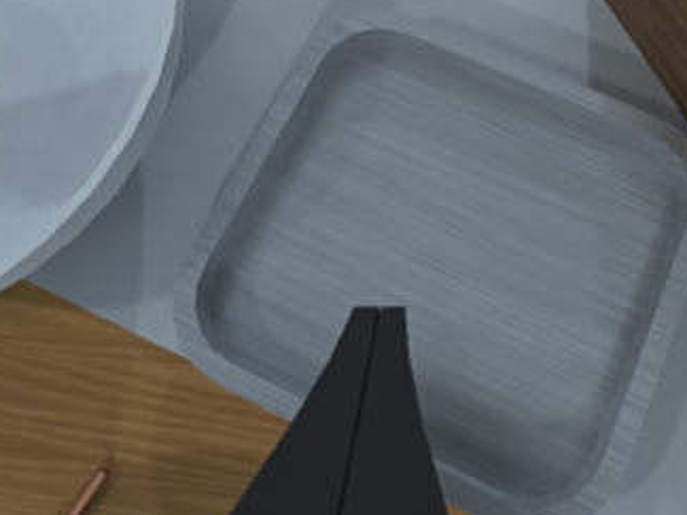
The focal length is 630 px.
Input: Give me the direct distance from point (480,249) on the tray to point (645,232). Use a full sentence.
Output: The direct distance between point (480,249) on the tray and point (645,232) works out to 56 mm.
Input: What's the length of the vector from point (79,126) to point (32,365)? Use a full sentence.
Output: The Euclidean distance from point (79,126) to point (32,365) measures 82 mm.
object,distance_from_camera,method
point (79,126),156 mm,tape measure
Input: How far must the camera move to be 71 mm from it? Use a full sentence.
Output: It works out to 85 mm.
